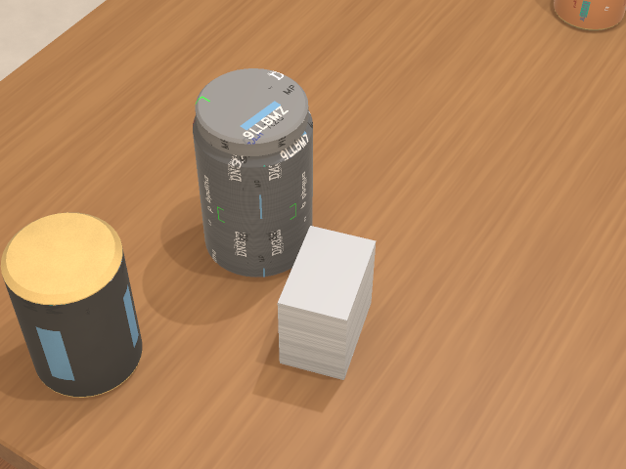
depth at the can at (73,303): 60.9 cm
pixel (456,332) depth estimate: 72.4 cm
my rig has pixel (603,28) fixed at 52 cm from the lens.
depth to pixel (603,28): 52 cm
